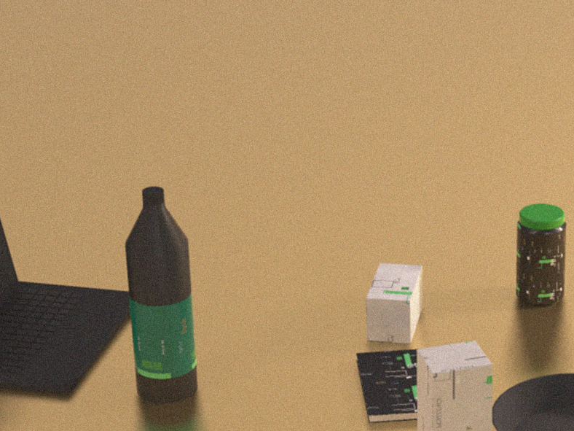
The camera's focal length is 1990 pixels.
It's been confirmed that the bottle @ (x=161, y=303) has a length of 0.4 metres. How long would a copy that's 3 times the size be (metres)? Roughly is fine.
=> That comes to 1.2 metres.
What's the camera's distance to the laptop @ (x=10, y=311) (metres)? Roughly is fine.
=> 3.8 metres from the camera.
